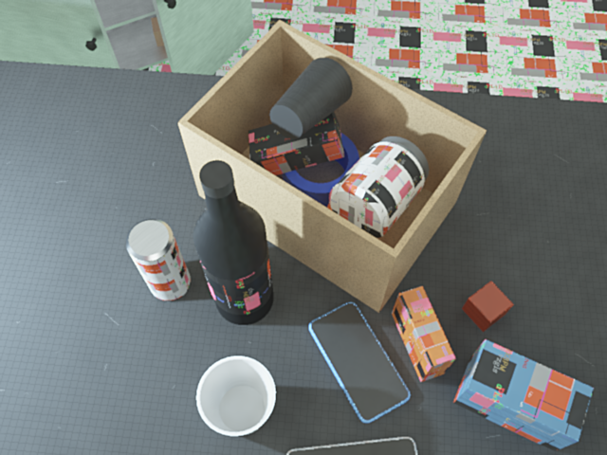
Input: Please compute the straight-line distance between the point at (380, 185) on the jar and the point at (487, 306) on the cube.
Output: 208 mm
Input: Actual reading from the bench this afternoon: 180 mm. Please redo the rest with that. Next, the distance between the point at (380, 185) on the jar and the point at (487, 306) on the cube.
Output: 180 mm
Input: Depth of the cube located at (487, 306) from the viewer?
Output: 674 mm
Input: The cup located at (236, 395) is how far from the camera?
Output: 661 mm
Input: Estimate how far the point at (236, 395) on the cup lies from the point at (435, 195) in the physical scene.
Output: 289 mm
